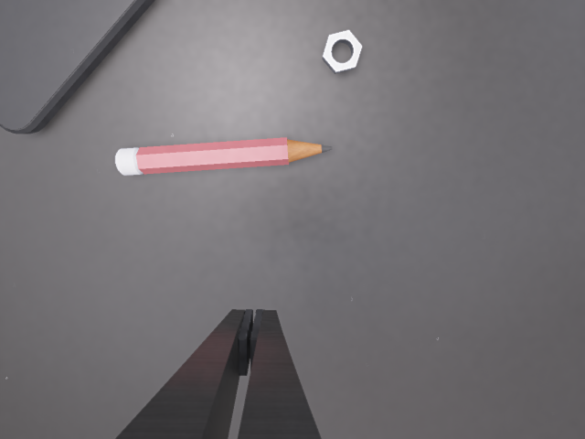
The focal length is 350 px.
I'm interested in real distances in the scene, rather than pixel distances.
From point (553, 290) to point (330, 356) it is 10.9 cm.
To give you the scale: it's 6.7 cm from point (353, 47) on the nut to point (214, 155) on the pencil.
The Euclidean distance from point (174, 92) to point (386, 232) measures 10.8 cm.
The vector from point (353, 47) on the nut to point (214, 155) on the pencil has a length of 6.7 cm.
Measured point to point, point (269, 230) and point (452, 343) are 10.6 cm apart.
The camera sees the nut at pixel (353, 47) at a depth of 13.2 cm.
